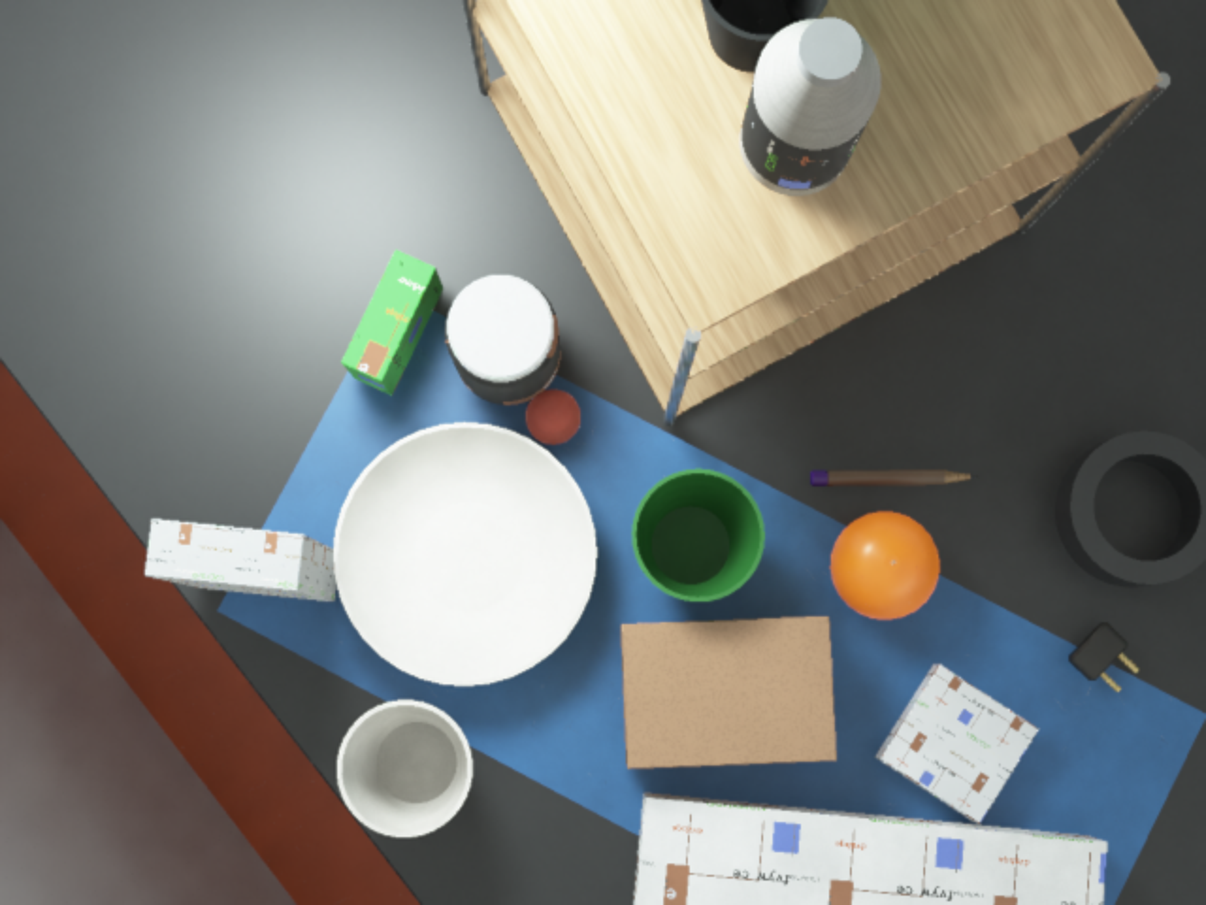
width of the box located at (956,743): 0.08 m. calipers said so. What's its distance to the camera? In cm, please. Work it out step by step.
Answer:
Physical size = 8.0 cm (as stated)
Opposite edges: (904, 710), (1009, 776)
Size in the image = sqrt((1009 - 904)^2 + (776 - 710)^2) = 124 px
Focal length ≈ 2000 px
Distance from the camera = focal length * physical size / size in the image = 2000 * 8.0 / 124 = 129.0 cm
